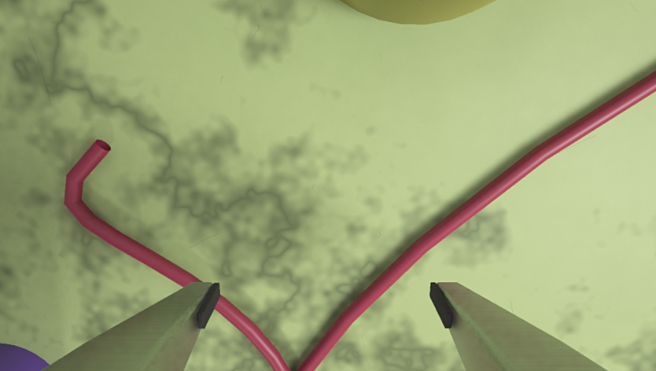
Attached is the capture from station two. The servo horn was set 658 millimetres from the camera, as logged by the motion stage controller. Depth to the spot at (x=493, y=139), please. 154 millimetres from the camera.
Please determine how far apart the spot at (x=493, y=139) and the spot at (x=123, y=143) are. About 142 millimetres, straight-line.
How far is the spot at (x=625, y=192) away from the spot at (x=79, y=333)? About 236 millimetres apart.
